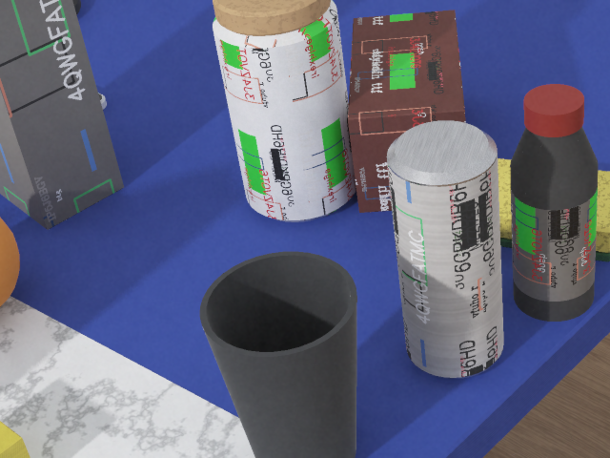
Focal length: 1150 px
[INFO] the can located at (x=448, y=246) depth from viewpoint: 55 cm
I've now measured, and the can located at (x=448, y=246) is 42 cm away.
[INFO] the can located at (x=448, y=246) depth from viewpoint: 42 cm
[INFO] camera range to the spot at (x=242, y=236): 56.1 cm
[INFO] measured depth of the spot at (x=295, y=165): 53.8 cm
